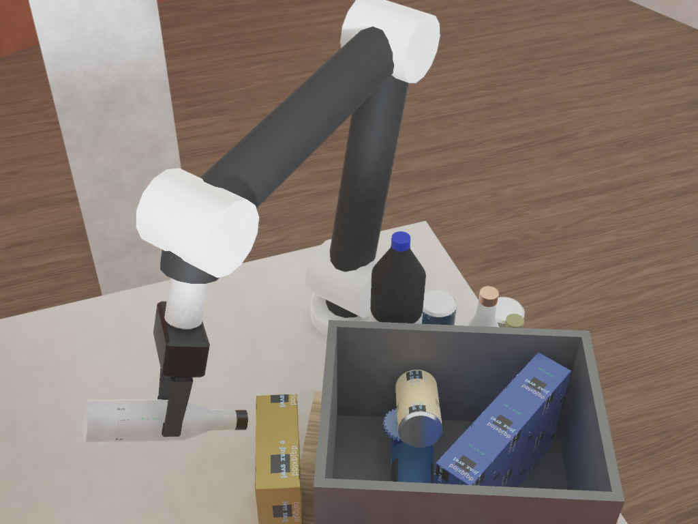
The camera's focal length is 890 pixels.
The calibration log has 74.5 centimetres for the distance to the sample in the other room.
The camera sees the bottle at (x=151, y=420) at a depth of 125.5 centimetres.
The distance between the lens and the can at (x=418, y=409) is 131 centimetres.
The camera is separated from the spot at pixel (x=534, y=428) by 131.3 centimetres.
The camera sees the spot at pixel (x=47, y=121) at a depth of 325.1 centimetres.
